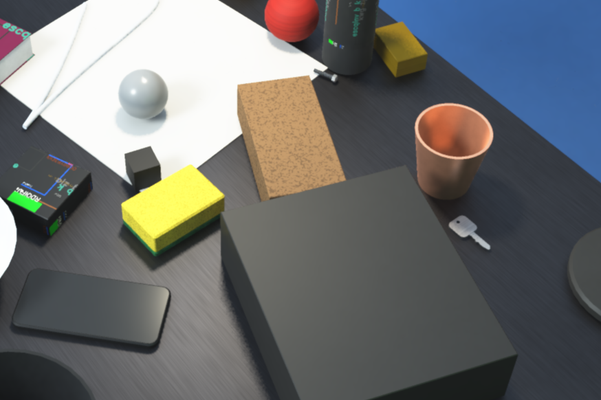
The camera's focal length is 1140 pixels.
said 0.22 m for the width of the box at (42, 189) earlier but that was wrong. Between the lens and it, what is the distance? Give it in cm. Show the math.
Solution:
True size ≈ 8.3 cm
Edges: (15, 162), (71, 212)
Apparent size = sqrt((71 - 15)^2 + (212 - 162)^2) = 75 px
Depth = focal length * true size / apparent size = 1140 * 8.3 / 75 = 126.2 cm
